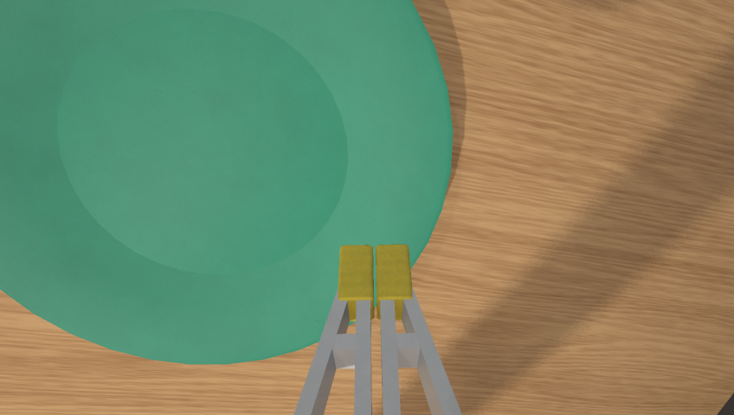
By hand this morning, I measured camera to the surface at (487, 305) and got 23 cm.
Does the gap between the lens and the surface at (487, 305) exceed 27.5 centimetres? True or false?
false
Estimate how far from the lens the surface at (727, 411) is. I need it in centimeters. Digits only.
29.7
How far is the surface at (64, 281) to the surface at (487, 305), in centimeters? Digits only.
20.1
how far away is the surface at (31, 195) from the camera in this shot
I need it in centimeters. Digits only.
16.4
